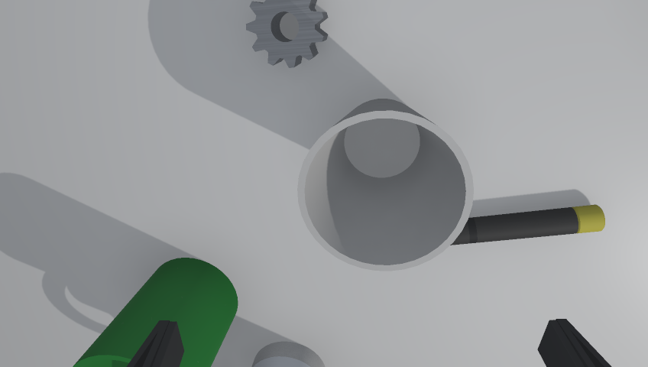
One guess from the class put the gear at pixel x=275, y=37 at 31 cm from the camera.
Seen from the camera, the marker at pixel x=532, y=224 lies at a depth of 24 cm.
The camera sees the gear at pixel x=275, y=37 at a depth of 21 cm.
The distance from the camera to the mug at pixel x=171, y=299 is 25 cm.
